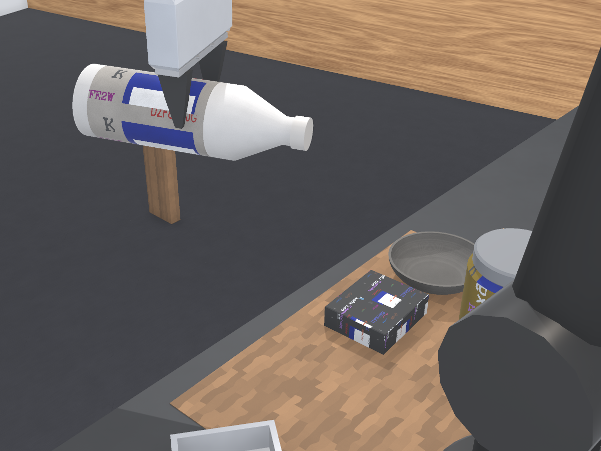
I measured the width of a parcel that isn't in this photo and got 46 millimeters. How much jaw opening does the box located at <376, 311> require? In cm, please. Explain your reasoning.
Distance ≈ 80.3 cm
Endpoints: (341, 293), (411, 327)
Span in pixels = √((411 − 341)² + (327 − 293)²) = 78 px
Focal length ≈ 760 px
Real span = distance × span in pixels / focal length = 80.3 × 78 / 760 = 8.2 cm
